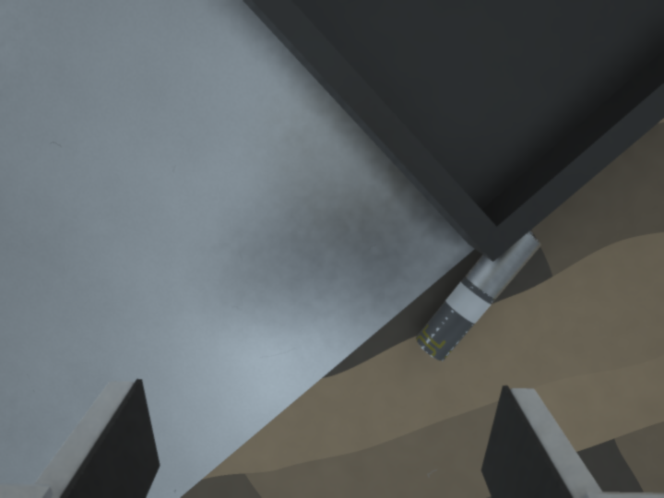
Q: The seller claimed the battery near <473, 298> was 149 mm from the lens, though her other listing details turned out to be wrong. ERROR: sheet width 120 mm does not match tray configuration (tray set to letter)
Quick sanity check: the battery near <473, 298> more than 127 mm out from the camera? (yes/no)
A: no
